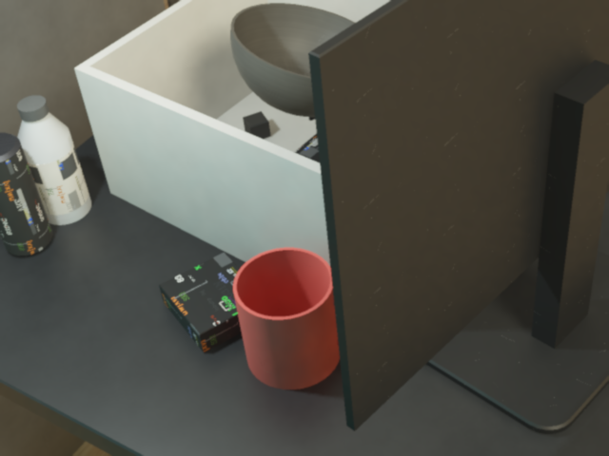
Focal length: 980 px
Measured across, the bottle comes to 5 cm.
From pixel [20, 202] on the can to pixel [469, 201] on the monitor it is 51.7 cm.
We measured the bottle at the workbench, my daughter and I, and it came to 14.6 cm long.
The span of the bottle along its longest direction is 14.6 cm.
